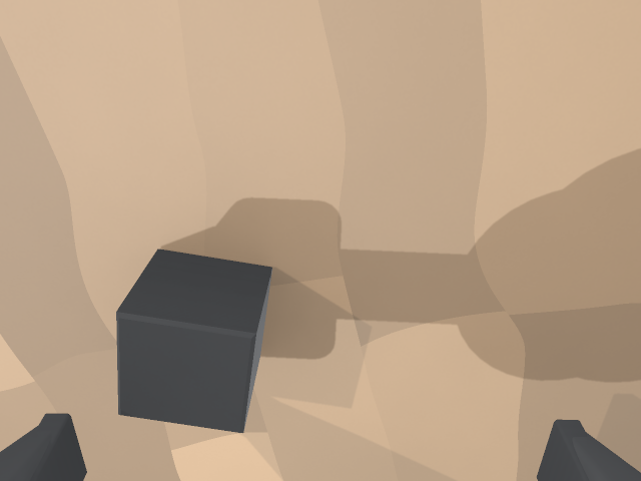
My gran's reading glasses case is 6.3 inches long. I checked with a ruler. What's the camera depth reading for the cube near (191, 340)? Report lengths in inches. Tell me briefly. Along the camera's viewing axis, the cube near (191, 340) is 4.6 inches out.
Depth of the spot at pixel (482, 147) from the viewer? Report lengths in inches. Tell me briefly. Relative to the camera, the spot at pixel (482, 147) sits at a depth of 5 inches.
